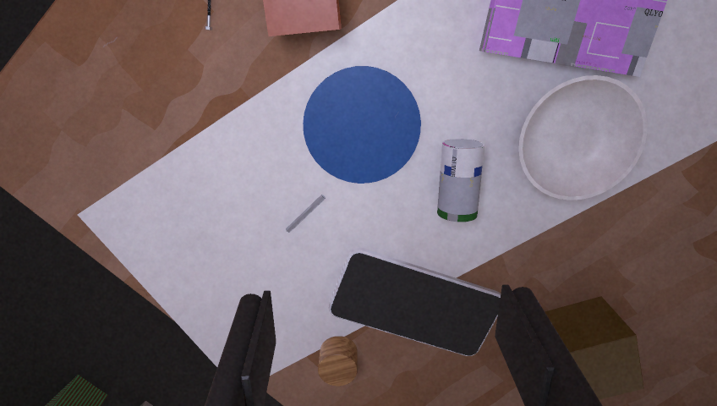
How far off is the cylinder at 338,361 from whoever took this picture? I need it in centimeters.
About 42.7 centimeters

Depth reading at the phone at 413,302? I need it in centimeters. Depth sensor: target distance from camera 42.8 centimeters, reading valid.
42.8 centimeters

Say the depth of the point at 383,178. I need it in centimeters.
About 38.9 centimeters

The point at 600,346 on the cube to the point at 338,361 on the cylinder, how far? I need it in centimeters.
About 22.6 centimeters

